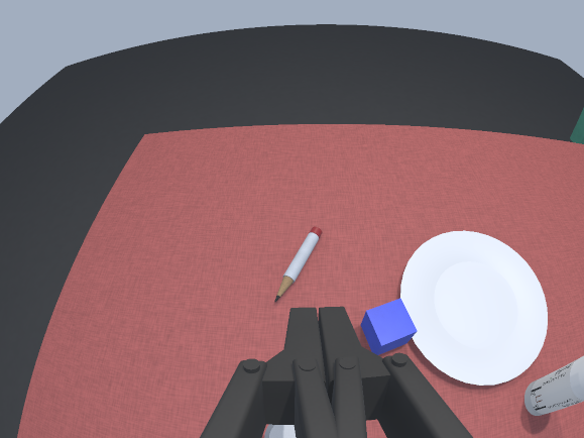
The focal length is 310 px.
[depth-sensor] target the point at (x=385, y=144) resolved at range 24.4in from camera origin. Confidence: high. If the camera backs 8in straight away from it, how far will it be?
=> 32.4in
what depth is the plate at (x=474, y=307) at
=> 14.6in
